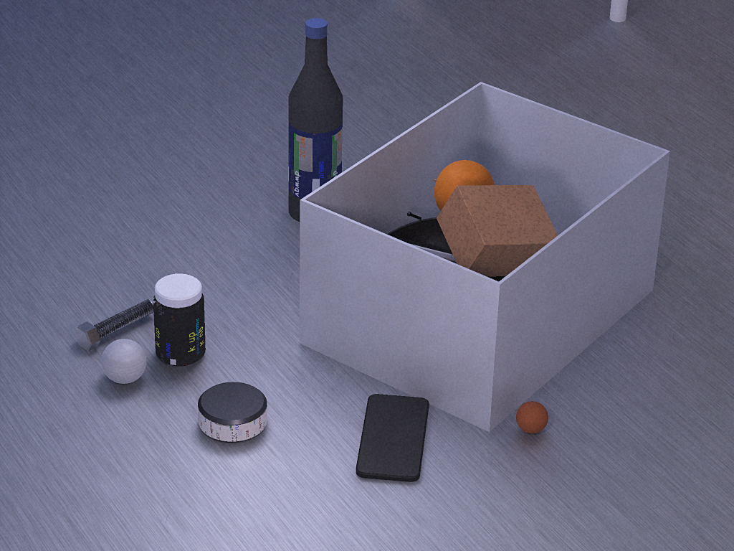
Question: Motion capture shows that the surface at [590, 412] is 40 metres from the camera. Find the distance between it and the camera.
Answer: About 2.49 metres, going by the photo. Is 40 metres a typo?

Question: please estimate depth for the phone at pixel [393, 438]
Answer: About 2.43 metres

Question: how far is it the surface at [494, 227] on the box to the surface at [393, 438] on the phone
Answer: About 0.29 metres

